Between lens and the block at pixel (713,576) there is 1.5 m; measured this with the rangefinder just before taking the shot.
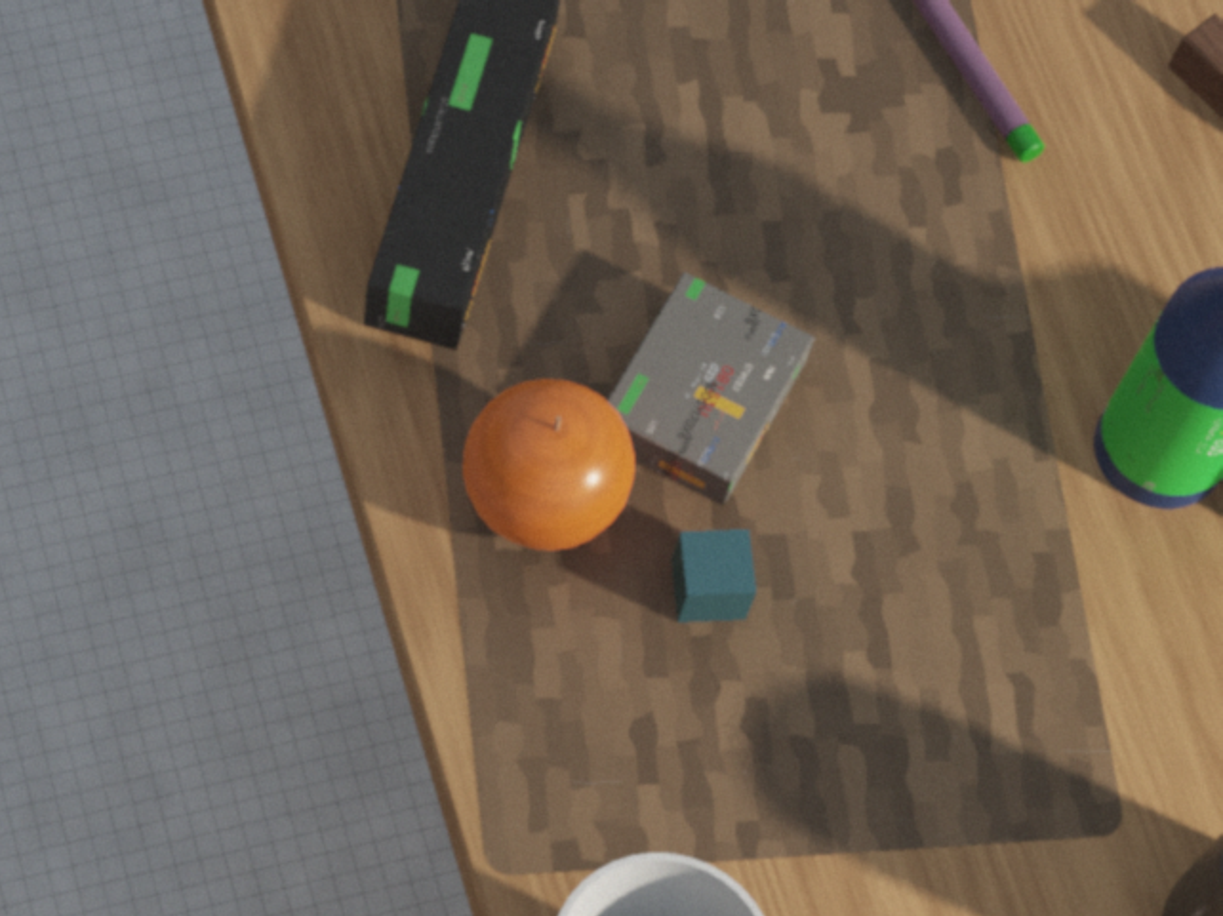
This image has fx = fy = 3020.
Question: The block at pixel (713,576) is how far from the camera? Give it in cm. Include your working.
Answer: Depth = 150.0 cm (given)
There's nothing to calculate: the depth is 150.0 cm.
